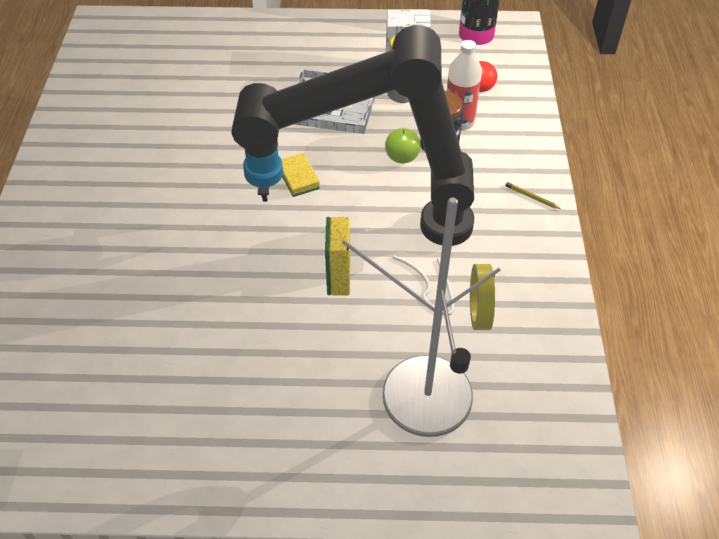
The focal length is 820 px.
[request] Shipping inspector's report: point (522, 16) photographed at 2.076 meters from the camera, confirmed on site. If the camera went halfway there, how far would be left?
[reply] 1.038 meters.
